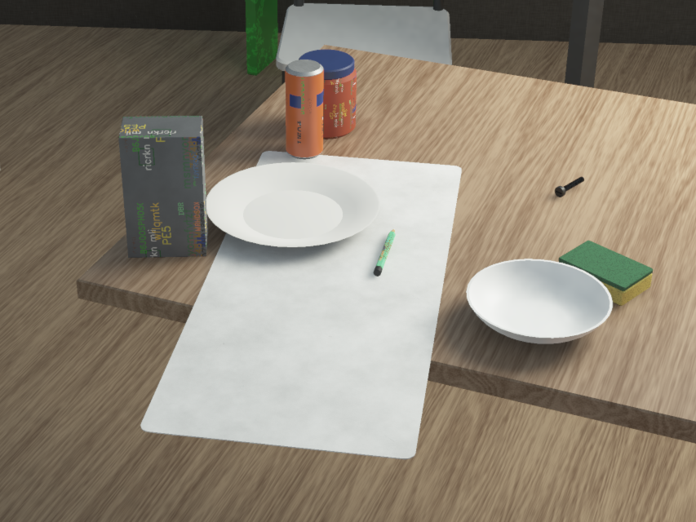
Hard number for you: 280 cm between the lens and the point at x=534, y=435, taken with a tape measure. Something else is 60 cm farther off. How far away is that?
340 cm
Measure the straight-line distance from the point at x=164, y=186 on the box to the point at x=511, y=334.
45 cm
